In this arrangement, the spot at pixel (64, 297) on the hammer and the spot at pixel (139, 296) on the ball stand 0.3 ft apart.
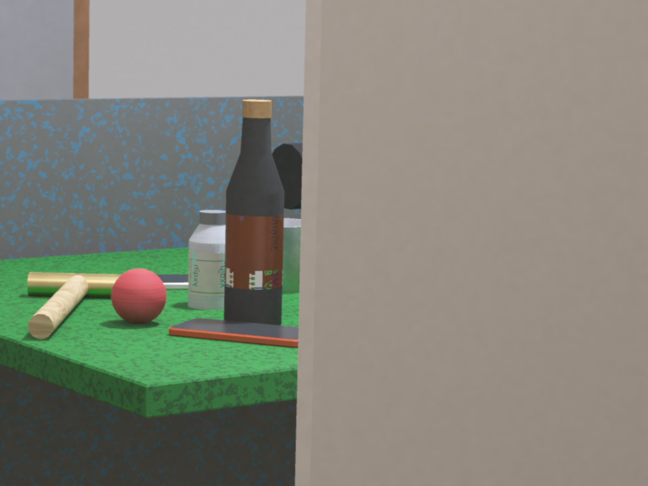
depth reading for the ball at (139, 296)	6.5 ft
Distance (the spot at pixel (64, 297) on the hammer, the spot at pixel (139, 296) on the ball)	0.3 ft
